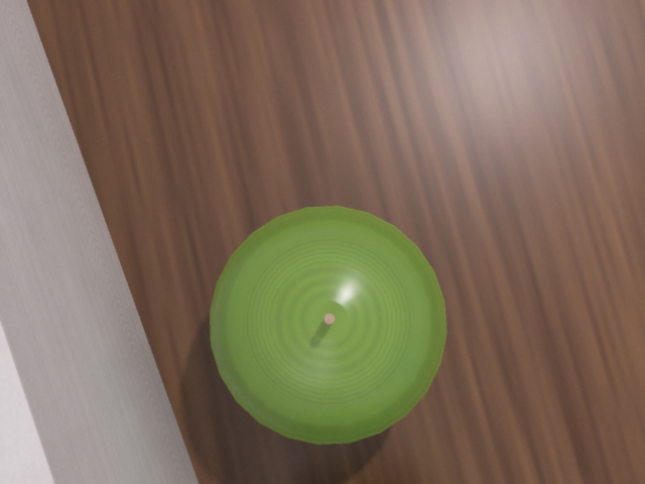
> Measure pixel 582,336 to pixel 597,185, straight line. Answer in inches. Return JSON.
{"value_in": 2.1}
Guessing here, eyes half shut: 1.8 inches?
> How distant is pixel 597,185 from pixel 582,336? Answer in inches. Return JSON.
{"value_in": 2.1}
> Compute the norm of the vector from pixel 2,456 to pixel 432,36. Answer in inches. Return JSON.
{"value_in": 7.9}
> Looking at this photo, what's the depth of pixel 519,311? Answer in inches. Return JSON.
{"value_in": 10.5}
